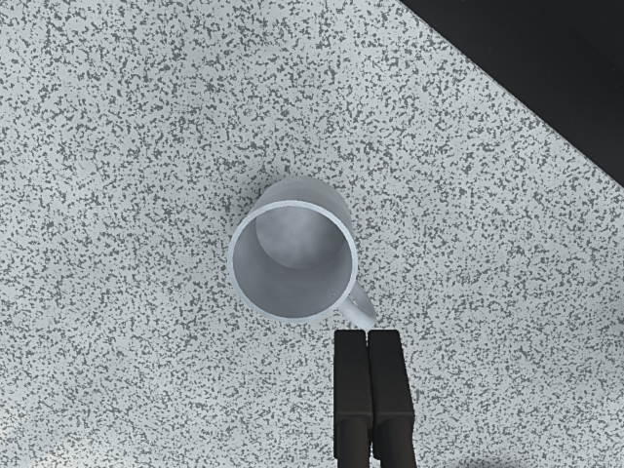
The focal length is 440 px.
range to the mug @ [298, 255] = 321 mm
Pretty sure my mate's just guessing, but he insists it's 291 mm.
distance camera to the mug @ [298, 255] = 321 mm
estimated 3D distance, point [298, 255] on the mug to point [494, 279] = 149 mm
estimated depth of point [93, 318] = 347 mm
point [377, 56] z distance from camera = 283 mm
